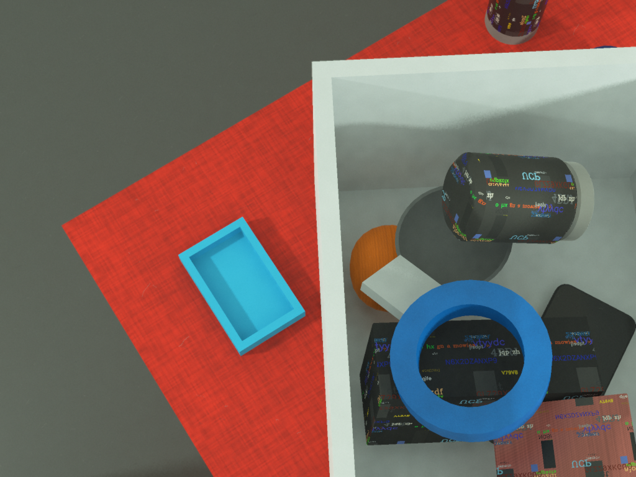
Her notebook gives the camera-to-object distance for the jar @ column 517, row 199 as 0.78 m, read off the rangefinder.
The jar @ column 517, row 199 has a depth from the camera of 0.78 m.
